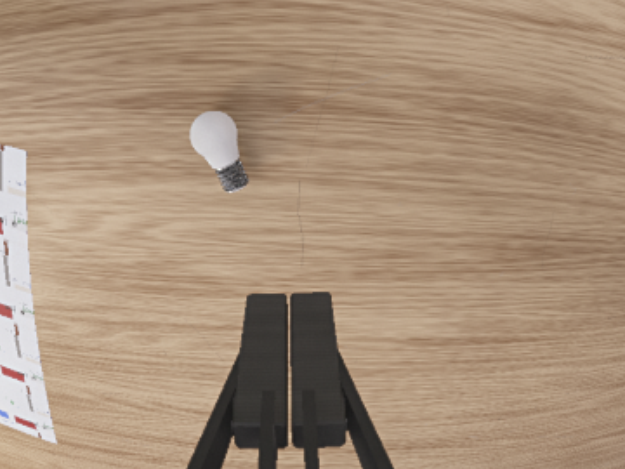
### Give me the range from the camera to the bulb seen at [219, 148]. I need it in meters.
0.196m.

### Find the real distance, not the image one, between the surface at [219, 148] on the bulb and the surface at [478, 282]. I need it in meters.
0.174m.

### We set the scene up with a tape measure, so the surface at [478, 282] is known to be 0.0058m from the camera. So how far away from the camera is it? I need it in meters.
Roughly 0.264m. The 0.0058m figure must have the wrong number or unit.

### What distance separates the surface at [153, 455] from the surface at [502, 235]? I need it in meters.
0.338m.

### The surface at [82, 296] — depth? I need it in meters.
0.261m.

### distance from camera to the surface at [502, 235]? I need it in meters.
0.248m.

